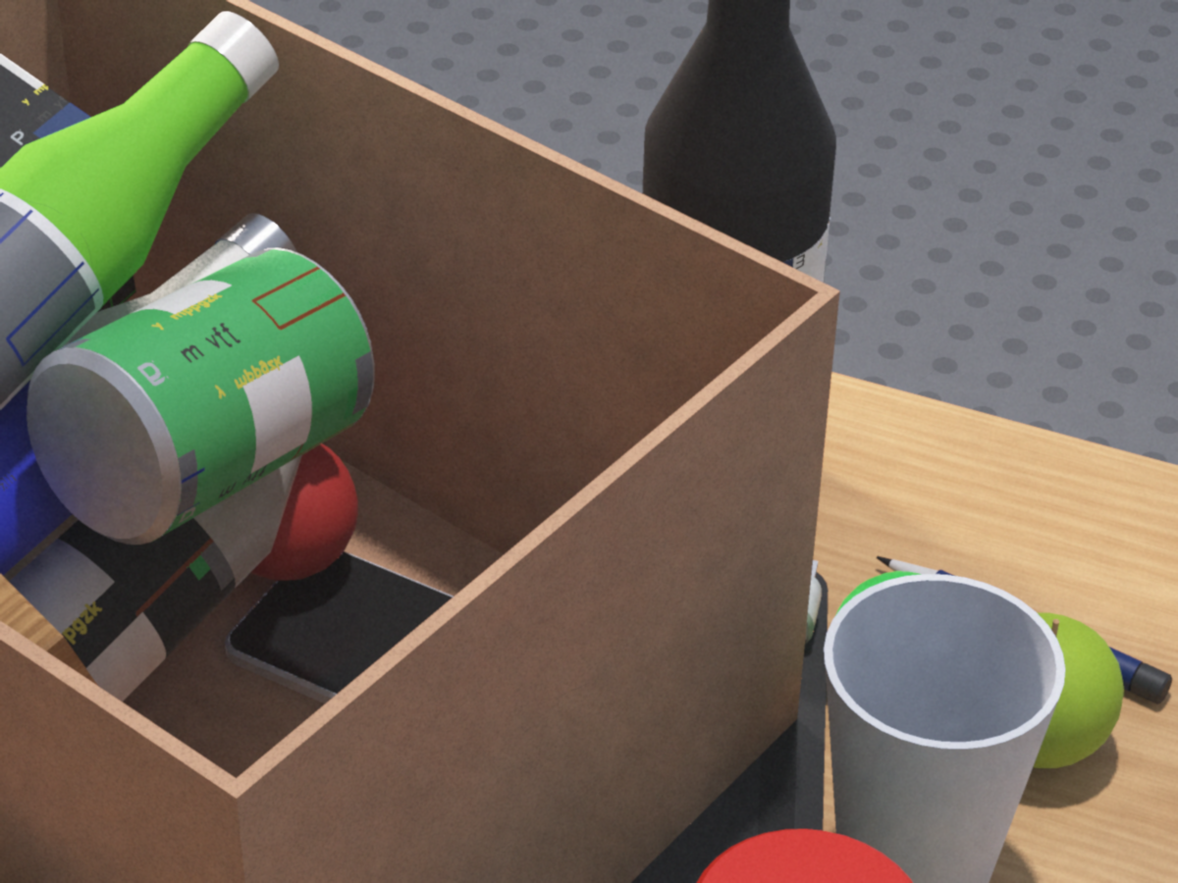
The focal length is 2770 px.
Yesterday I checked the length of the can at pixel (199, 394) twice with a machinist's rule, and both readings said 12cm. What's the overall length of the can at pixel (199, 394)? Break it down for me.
True size ≈ 12.0 cm (as stated)
Answer: 12.0 cm
